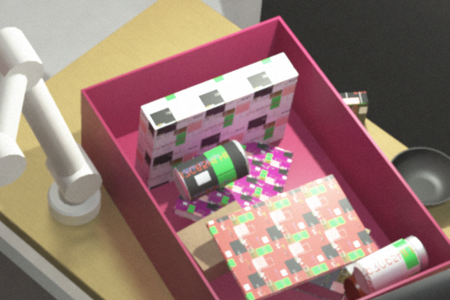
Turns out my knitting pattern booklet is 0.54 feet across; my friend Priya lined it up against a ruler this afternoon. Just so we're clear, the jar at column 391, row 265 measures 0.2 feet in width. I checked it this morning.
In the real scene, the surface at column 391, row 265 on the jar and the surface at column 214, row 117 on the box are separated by 1.4 feet, point to point.
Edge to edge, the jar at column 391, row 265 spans 0.2 feet.
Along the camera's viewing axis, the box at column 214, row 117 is 10.5 feet out.
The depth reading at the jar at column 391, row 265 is 9.9 feet.
